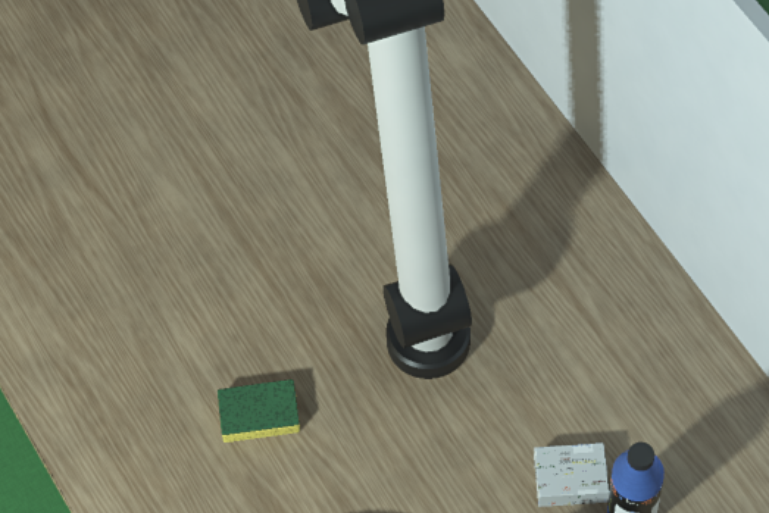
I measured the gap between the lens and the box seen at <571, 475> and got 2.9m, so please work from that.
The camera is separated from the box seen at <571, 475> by 2.9m.
